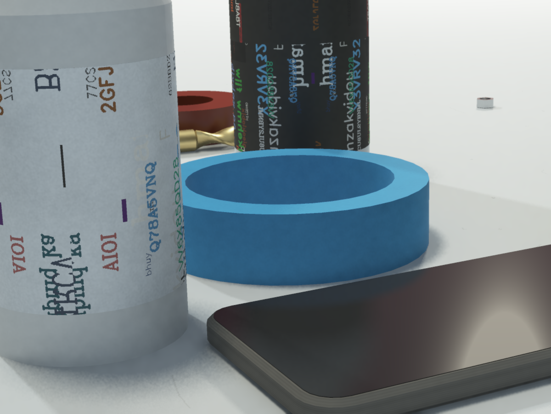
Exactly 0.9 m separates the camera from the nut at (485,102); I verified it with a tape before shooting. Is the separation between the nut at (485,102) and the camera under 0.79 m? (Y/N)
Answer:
N.
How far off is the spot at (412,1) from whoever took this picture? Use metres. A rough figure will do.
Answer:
~1.94 m.
